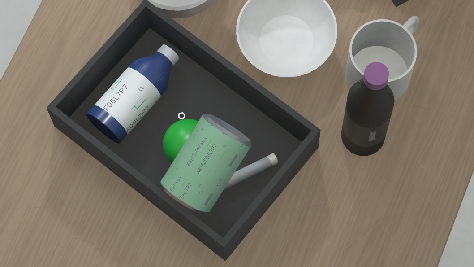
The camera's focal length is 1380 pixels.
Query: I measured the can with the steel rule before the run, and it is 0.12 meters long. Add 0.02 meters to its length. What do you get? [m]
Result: 0.14 meters
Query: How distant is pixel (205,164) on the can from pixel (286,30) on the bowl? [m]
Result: 0.29 meters
